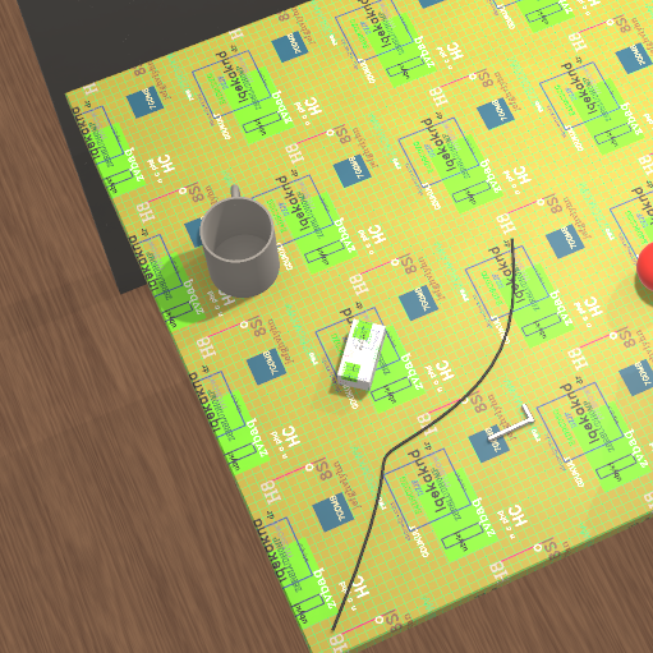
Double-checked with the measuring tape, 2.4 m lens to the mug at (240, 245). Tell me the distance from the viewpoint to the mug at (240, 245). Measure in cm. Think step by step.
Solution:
Depth ≈ 240.0 cm (your figure)
There's nothing to calculate: the depth is 240.0 cm.
